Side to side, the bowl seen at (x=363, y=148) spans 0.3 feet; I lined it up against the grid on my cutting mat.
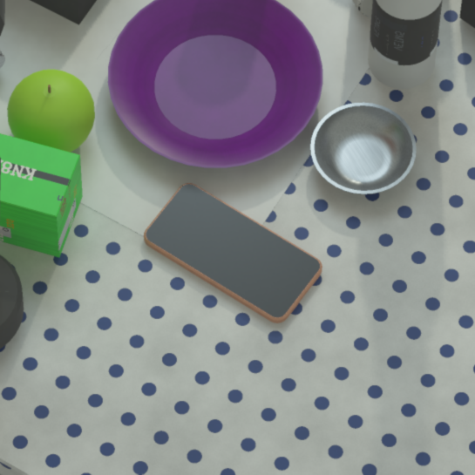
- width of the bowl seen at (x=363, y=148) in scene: 0.3 feet
